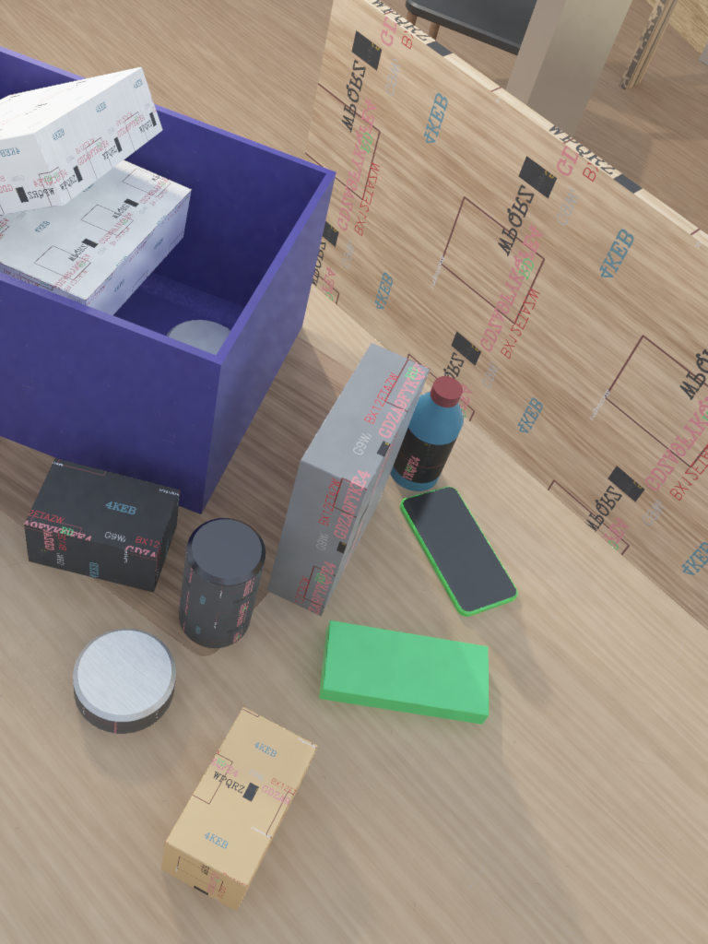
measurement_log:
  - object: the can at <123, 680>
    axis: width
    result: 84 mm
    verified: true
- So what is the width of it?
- 84 mm
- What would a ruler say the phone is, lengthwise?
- 145 mm
